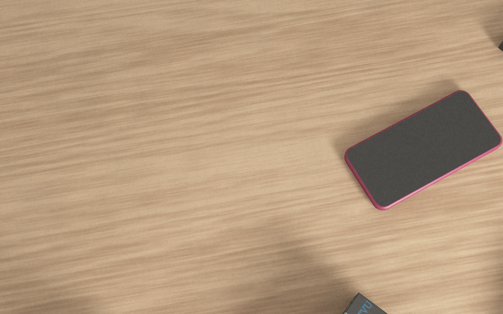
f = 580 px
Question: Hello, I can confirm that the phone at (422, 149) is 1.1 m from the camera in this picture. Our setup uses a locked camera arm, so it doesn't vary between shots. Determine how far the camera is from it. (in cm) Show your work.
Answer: Distance from the camera = 110.0 cm (your figure)
There's nothing to calculate: the depth is 110.0 cm.
